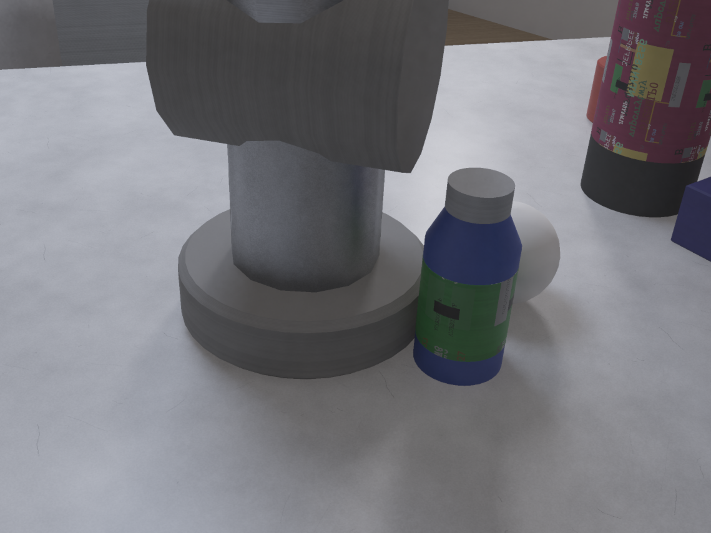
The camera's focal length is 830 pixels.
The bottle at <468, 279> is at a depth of 37 centimeters.
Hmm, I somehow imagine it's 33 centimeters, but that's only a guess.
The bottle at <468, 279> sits 37 centimeters from the camera.
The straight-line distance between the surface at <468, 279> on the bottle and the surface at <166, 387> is 15 centimeters.
